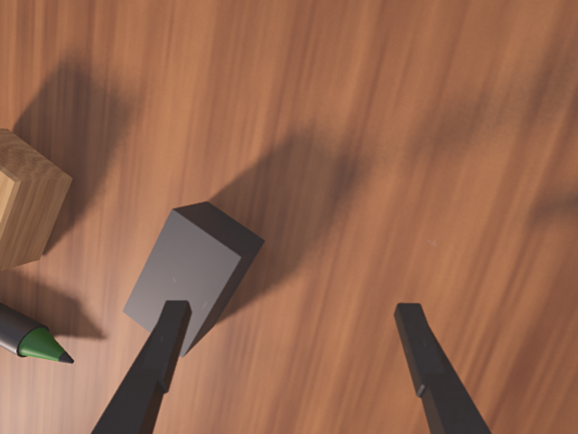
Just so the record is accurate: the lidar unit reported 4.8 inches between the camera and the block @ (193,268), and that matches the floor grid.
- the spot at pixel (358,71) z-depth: 4.8 inches
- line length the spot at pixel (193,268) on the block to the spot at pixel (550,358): 5.4 inches
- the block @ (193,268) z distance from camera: 4.8 inches
